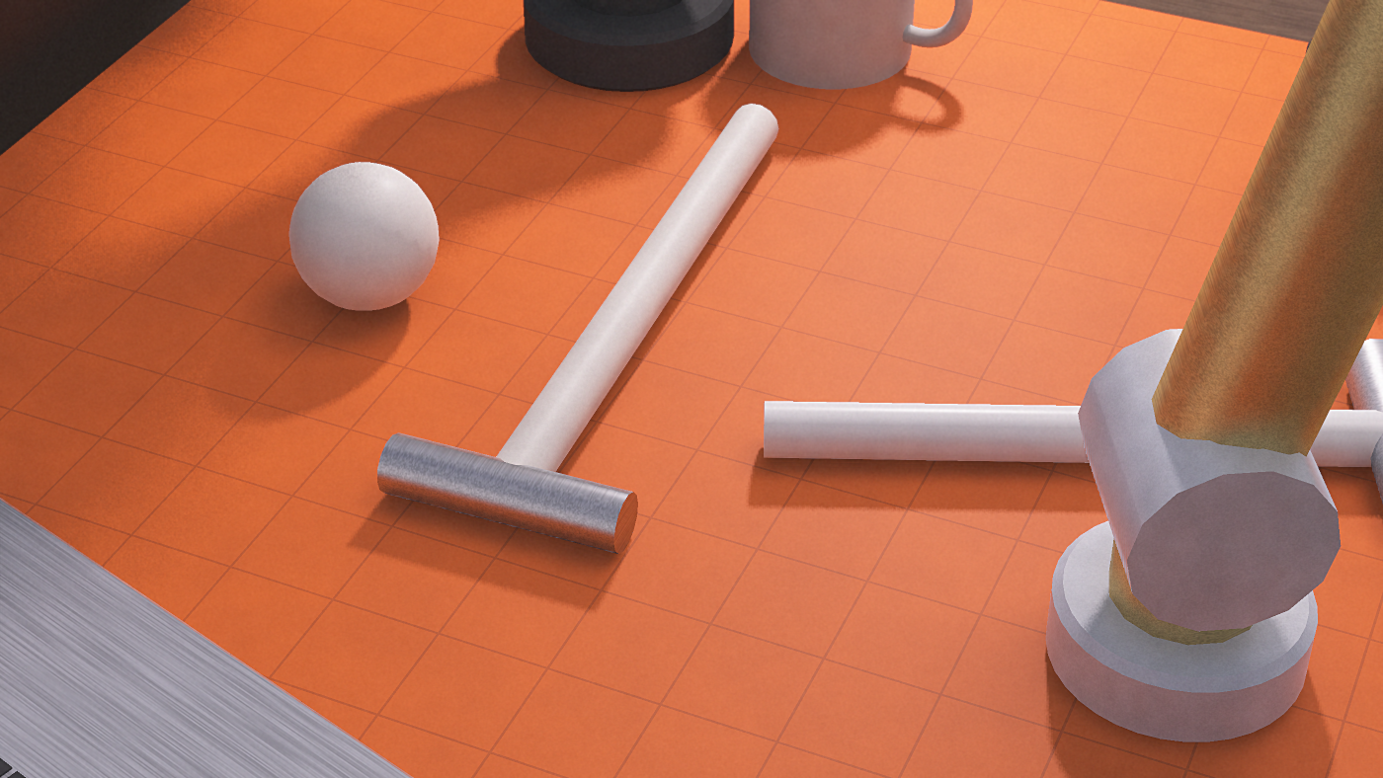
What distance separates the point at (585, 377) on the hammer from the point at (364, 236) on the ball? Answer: 12.6 cm
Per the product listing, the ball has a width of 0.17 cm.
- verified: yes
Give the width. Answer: 0.17 cm can't be right. It looks like about 6.8 cm.
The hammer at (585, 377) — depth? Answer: 106.3 cm
